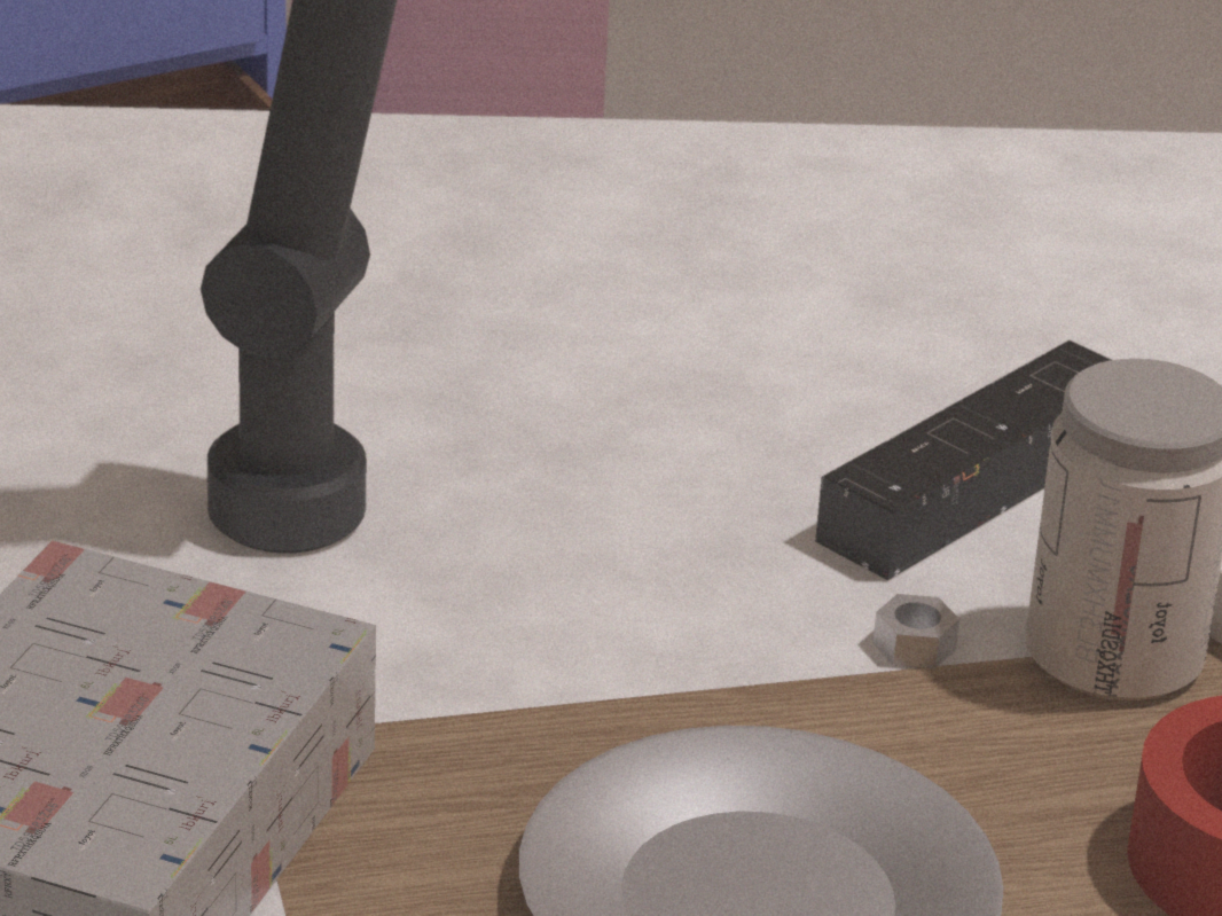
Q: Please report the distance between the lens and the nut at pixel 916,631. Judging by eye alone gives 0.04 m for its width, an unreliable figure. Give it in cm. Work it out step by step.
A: Real span ≈ 3.6 cm
Edge pixels: (875, 627), (957, 634)
Apparent span = √((957 − 875)² + (634 − 627)²) = 82 px
Focal length ≈ 3520 px
Distance from the camera = focal length × real span / apparent span = 3520 × 3.6 / 82 = 154.5 cm
